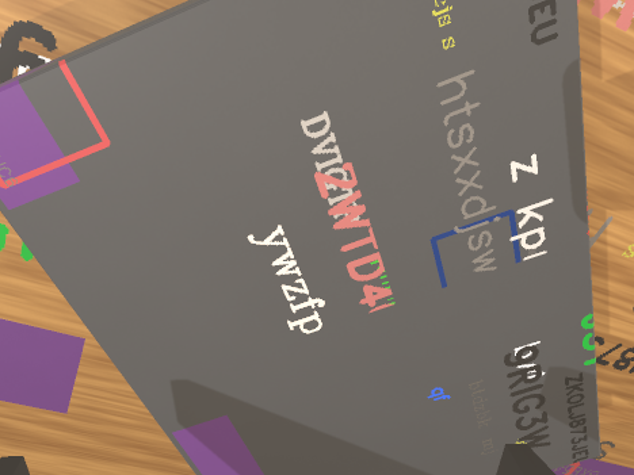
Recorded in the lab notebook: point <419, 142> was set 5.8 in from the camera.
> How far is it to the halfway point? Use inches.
2.9
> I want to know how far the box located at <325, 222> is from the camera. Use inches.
6.1
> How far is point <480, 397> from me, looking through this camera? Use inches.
7.9
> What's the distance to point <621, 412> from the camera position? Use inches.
12.2
